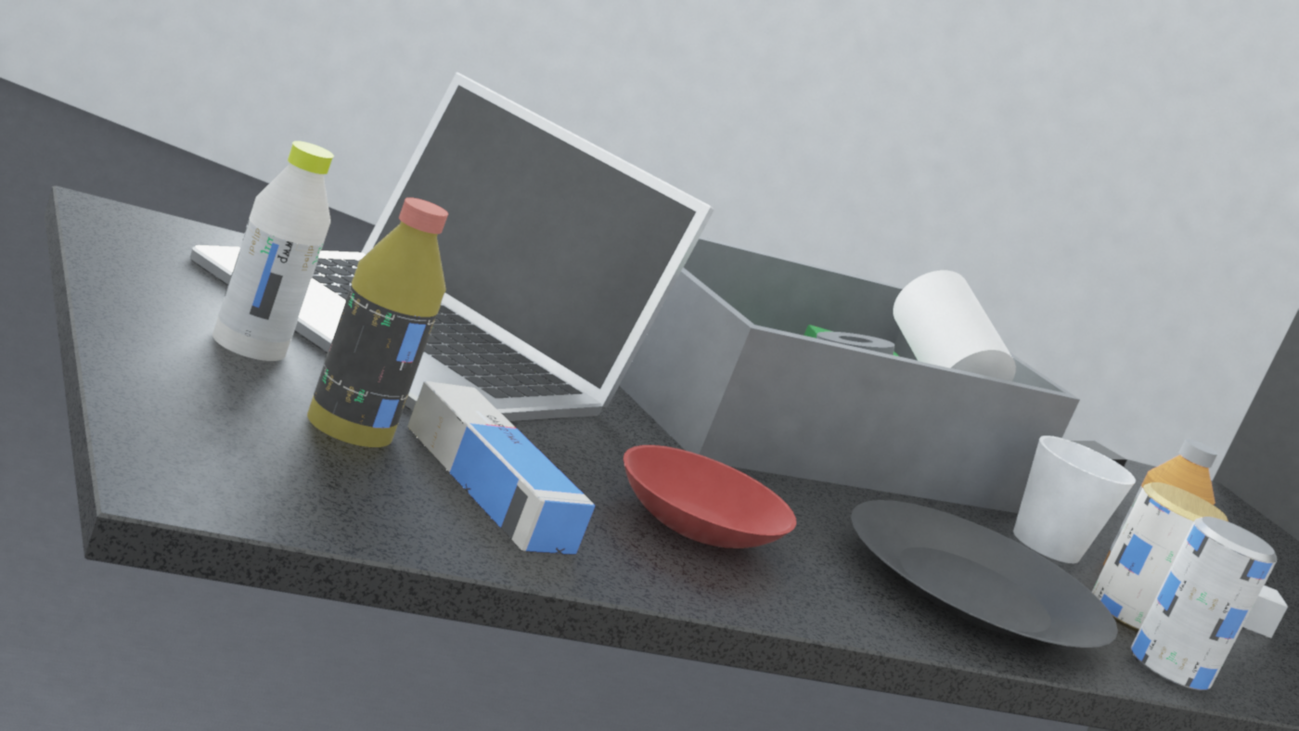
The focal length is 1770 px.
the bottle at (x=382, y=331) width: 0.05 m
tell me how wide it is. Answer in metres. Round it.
0.05
